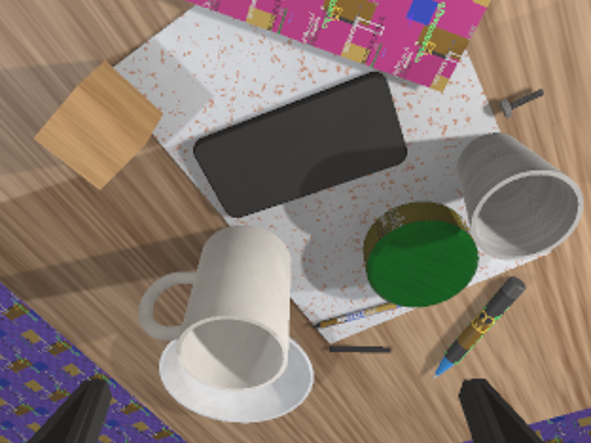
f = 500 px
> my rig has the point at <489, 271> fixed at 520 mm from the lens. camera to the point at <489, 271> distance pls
520 mm.
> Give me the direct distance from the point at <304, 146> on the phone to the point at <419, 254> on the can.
142 mm.
